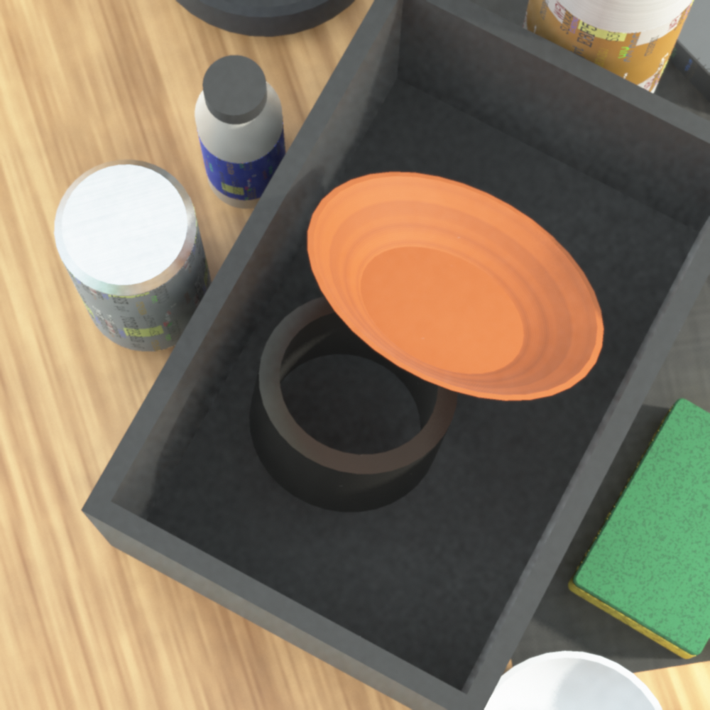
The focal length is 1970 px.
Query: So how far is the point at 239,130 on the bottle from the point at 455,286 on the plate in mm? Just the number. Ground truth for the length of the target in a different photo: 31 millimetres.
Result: 127
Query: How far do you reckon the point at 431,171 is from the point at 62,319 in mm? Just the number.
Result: 209
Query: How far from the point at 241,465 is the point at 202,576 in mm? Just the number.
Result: 137
